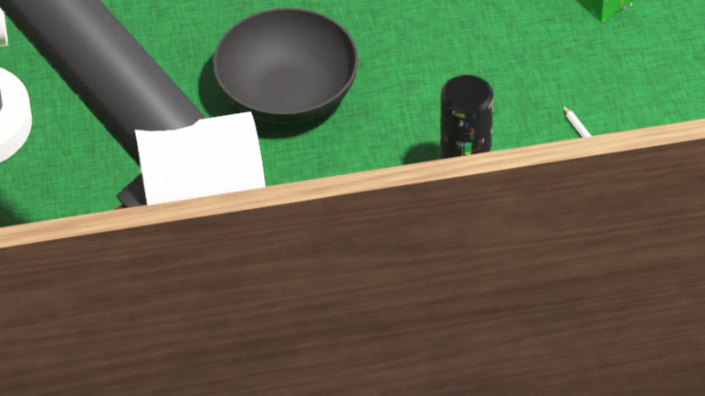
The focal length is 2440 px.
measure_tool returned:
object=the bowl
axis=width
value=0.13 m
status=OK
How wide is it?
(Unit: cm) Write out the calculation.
Physical size ≈ 13.0 cm (your figure)
No estimate is needed, so the answer is 13.0 cm.
